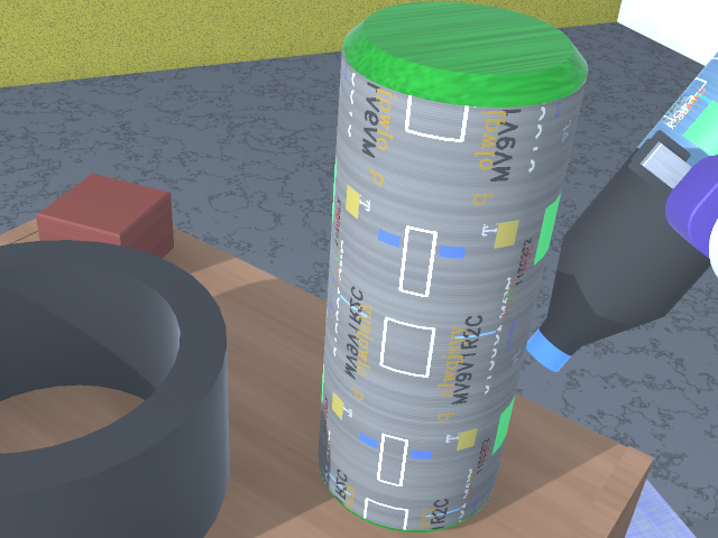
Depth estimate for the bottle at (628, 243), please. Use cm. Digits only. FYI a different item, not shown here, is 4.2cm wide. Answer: 56.2
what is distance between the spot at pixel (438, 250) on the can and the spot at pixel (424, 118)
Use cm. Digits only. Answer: 3
